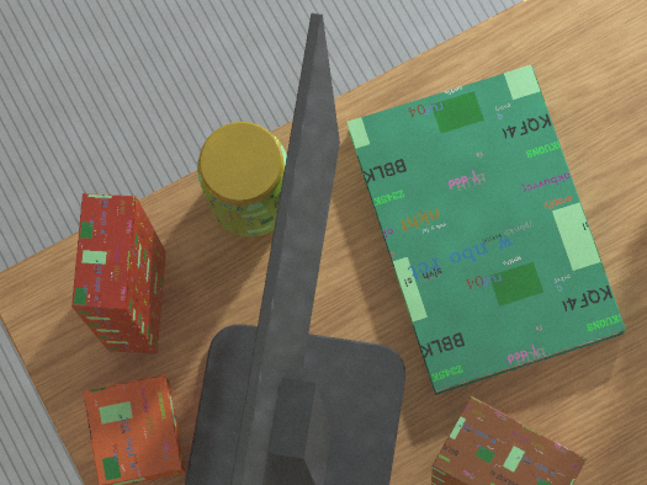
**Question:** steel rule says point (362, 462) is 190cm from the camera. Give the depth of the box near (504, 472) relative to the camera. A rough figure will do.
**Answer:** 172cm

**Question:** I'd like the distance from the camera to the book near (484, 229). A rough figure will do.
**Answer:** 193cm

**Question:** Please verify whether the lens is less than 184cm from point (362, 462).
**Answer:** no

